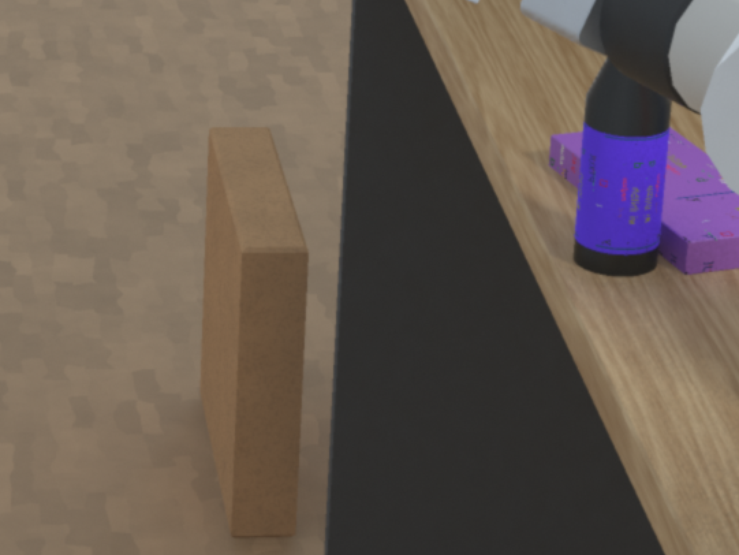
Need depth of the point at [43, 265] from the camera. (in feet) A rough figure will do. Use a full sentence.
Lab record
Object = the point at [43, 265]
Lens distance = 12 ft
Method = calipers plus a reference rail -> Measured from the camera, the point at [43, 265] is 12 ft away.
